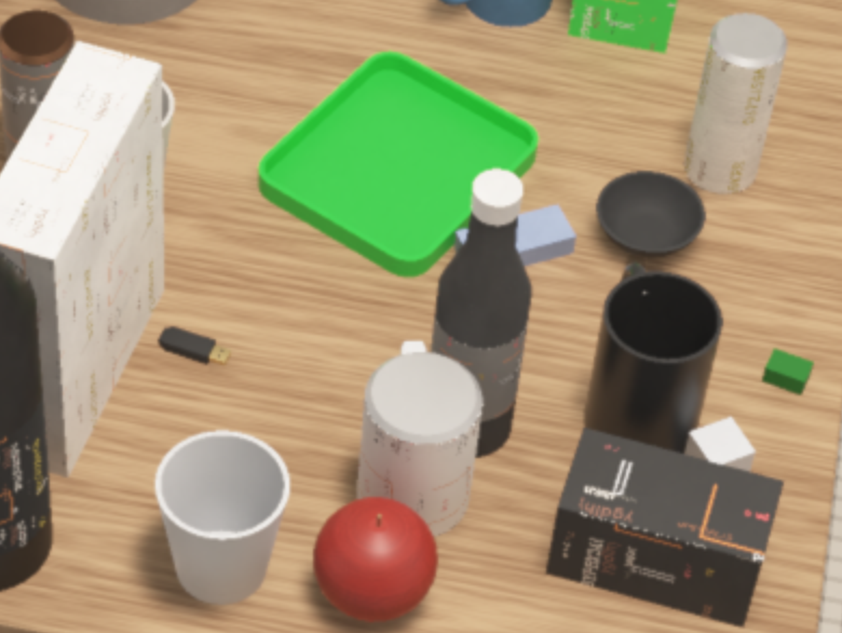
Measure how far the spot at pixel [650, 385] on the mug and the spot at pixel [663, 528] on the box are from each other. 0.1 meters.
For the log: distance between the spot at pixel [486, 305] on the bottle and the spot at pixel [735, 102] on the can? 0.31 meters.
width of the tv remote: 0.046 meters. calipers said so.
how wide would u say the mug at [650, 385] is 0.07 meters.
